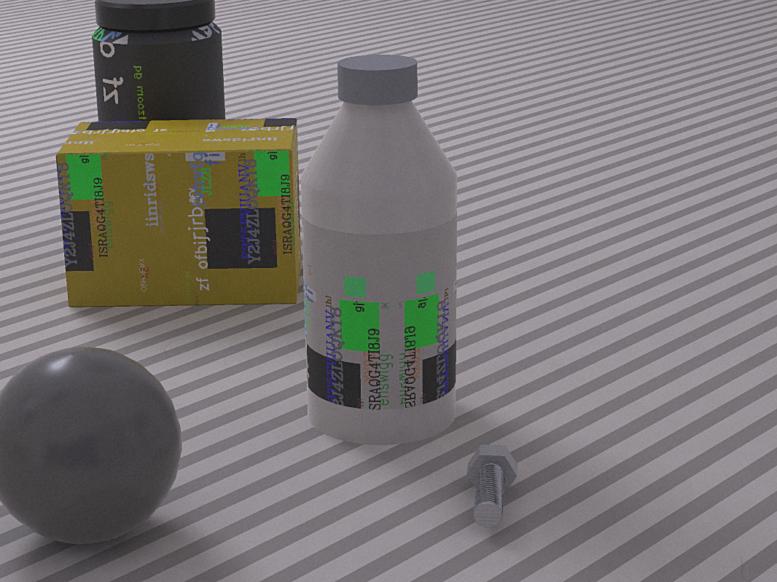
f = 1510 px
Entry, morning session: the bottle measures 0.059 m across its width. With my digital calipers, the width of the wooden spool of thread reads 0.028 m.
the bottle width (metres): 0.059
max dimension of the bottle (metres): 0.15
